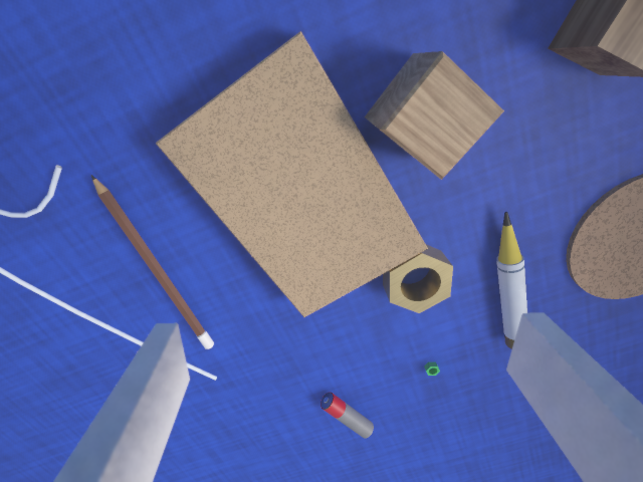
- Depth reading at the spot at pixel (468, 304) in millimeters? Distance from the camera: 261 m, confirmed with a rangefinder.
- Roughly 261mm. The 261 m figure must have the wrong number or unit.
